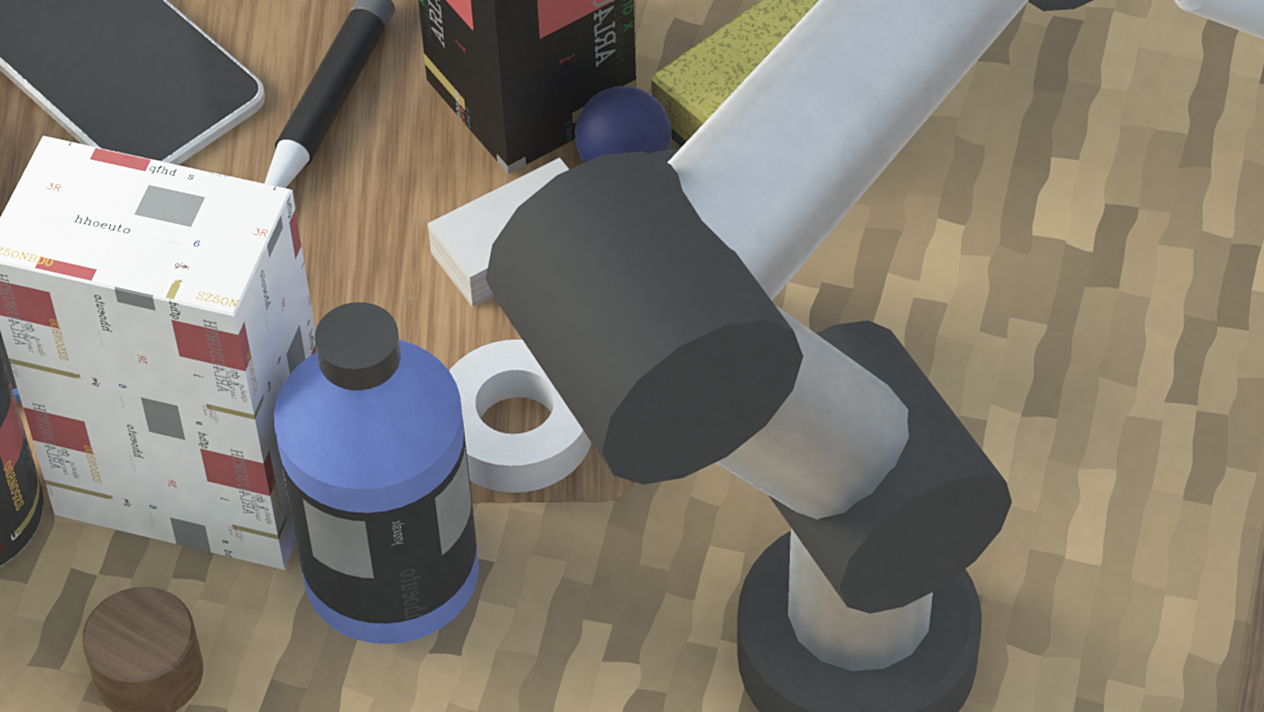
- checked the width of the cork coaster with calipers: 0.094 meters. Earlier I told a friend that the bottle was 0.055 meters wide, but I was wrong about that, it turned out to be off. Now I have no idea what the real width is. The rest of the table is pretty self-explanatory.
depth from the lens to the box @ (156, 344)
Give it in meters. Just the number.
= 1.183
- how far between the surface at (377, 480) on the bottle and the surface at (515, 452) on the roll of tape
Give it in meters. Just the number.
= 0.125
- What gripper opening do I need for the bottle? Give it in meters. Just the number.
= 0.067
